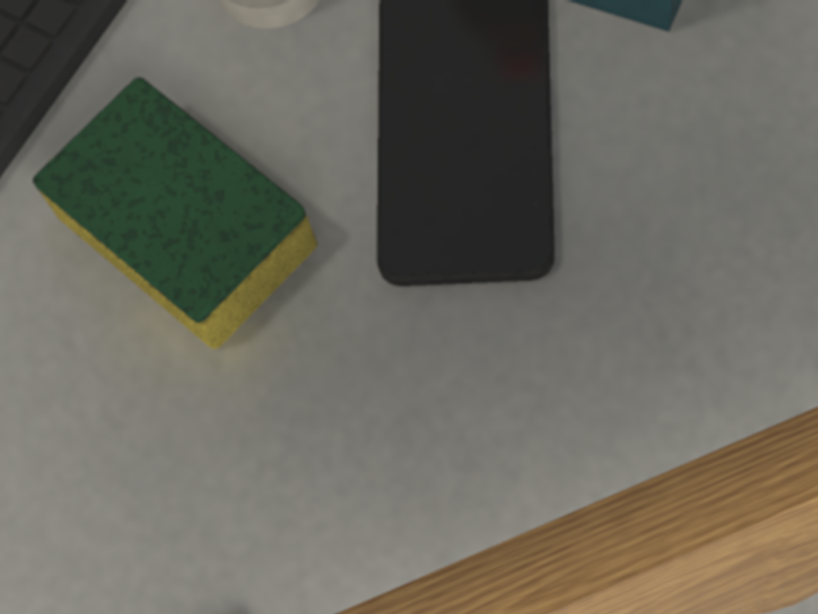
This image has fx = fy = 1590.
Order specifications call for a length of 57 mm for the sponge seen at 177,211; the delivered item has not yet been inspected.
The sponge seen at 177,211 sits 646 mm from the camera.
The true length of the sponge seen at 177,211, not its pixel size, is 104 mm.
